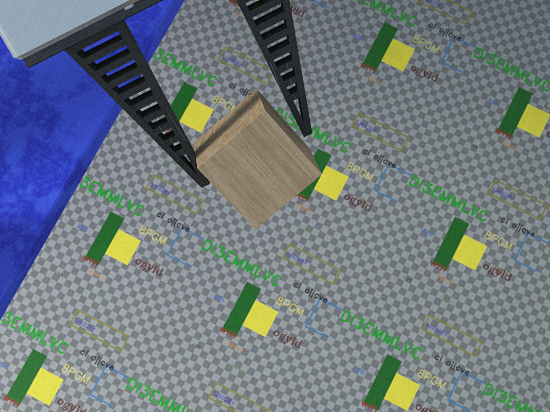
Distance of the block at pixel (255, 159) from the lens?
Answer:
Roughly 46.5 cm.
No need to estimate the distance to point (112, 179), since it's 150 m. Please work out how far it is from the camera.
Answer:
About 151.9 cm, going by the photo. Is 150 m a typo?
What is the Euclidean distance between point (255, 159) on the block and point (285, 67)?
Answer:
I'd say 4.2 cm.
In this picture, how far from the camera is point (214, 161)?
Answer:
The depth is 46.3 cm.
